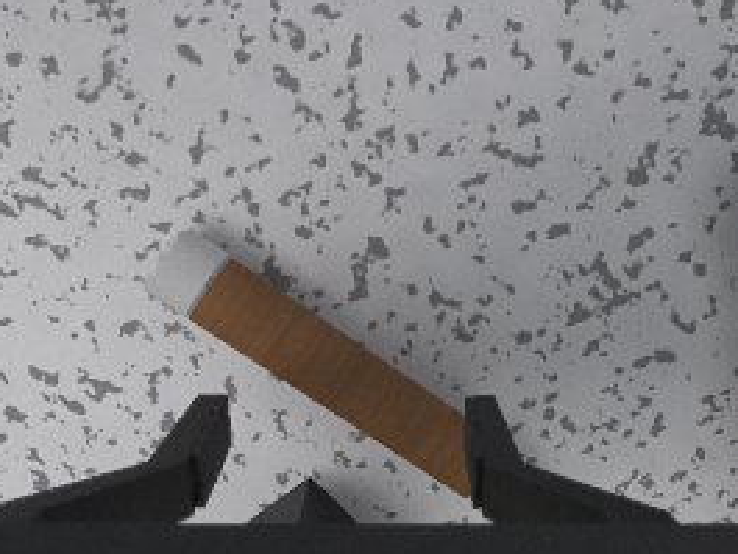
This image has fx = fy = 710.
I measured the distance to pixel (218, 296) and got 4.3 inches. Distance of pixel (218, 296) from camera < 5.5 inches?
yes
